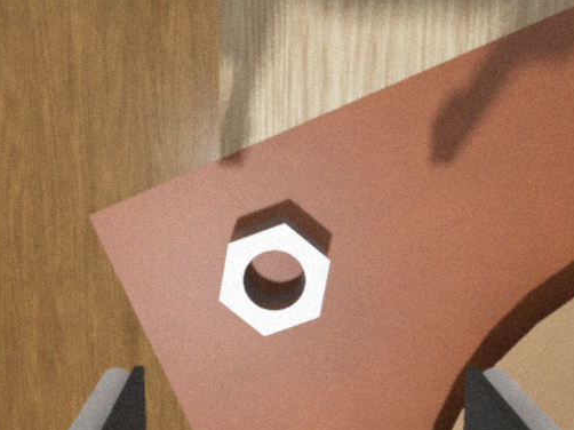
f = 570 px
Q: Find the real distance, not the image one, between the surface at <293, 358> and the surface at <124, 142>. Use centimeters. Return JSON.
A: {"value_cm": 99.1}
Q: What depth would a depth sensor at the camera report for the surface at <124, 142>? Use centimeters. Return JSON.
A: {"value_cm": 115.4}
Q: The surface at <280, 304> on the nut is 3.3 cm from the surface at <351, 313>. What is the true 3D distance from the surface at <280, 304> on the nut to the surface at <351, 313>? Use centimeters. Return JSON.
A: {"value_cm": 3.3}
